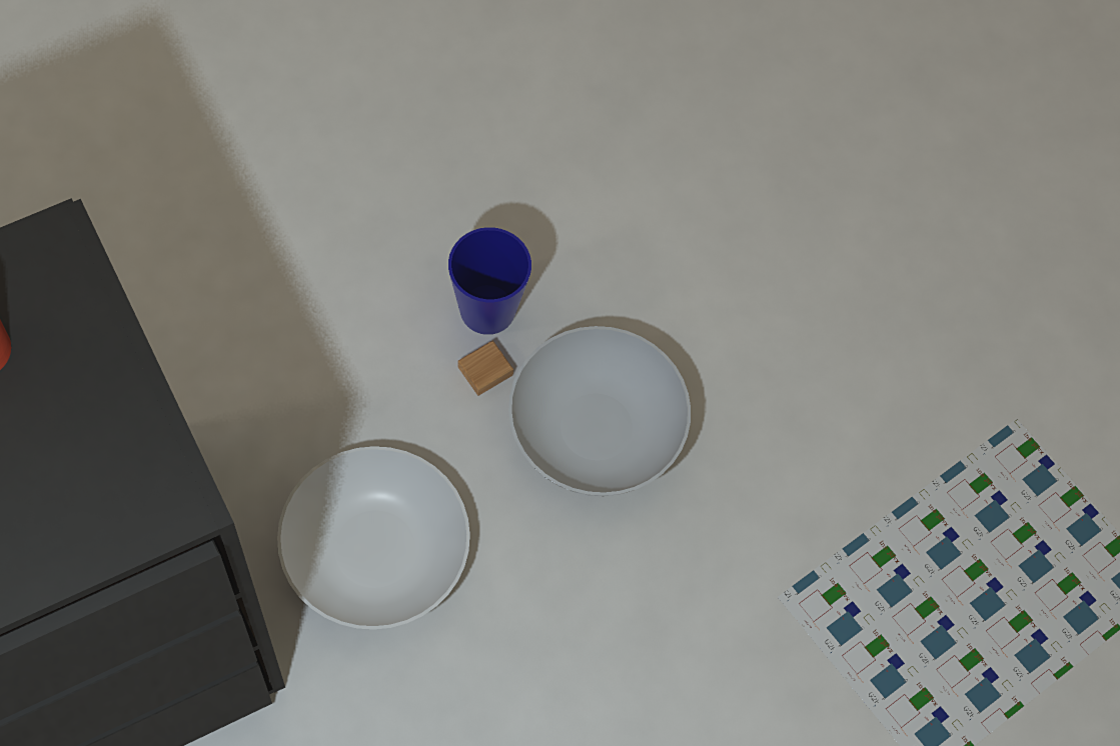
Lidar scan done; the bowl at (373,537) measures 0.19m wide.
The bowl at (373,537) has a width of 0.19m.
